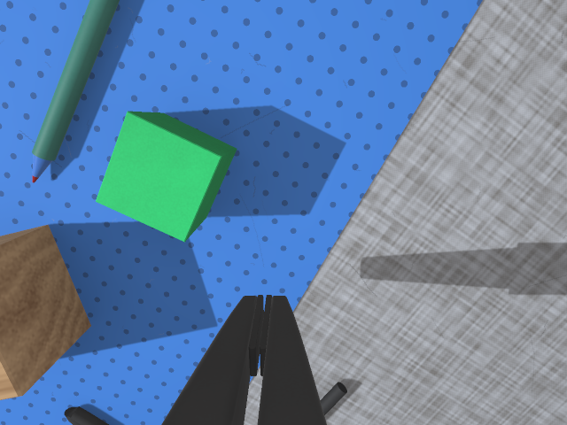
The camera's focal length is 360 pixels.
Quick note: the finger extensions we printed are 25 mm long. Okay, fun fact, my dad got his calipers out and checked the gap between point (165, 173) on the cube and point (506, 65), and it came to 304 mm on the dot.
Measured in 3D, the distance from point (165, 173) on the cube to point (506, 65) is 304 mm.
